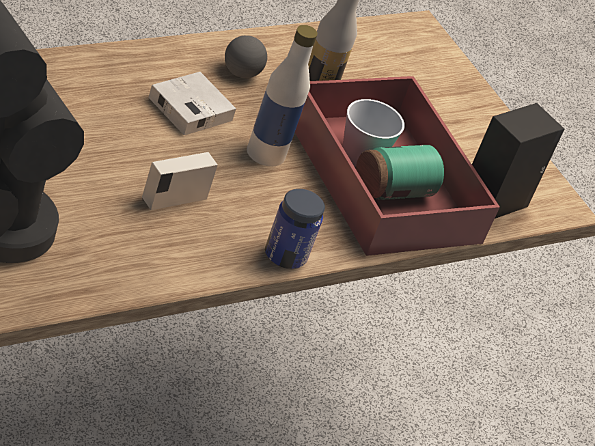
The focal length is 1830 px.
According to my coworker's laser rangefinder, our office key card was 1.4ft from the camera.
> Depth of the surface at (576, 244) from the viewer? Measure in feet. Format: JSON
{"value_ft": 12.9}
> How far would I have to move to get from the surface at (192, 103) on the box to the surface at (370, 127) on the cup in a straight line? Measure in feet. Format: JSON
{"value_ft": 0.9}
